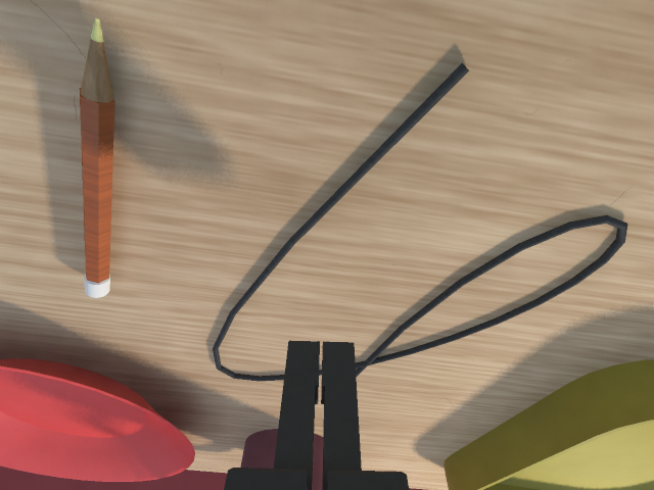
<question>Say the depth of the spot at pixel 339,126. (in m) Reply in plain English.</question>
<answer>The camera is 0.107 metres from the spot at pixel 339,126.</answer>
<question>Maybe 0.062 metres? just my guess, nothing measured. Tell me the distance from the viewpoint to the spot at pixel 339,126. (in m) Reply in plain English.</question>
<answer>Around 0.107 metres.</answer>
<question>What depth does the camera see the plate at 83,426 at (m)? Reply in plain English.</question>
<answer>Roughly 0.258 metres.</answer>
